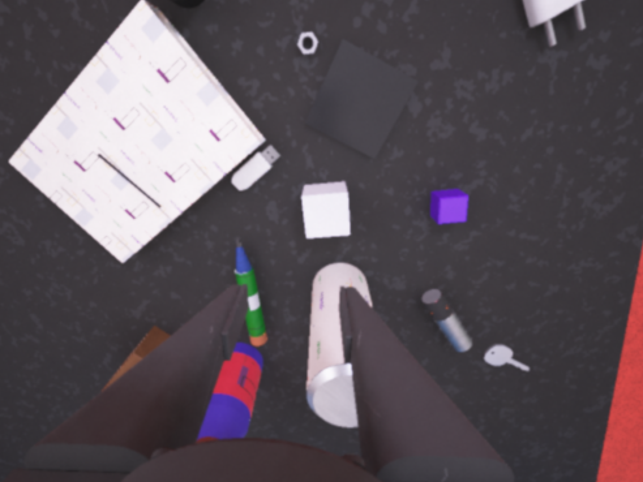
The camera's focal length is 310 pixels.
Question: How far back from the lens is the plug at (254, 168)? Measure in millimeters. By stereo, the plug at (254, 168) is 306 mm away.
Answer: 306 mm

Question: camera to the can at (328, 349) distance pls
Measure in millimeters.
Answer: 236 mm

